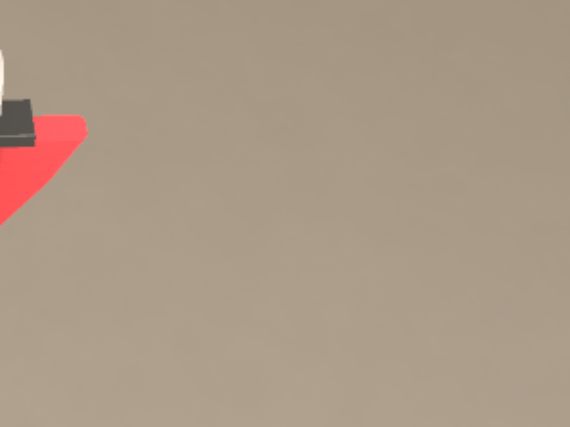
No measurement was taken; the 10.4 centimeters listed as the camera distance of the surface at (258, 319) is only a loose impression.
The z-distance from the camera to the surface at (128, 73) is 240.8 centimeters.
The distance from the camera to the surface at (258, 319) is 226 centimeters.
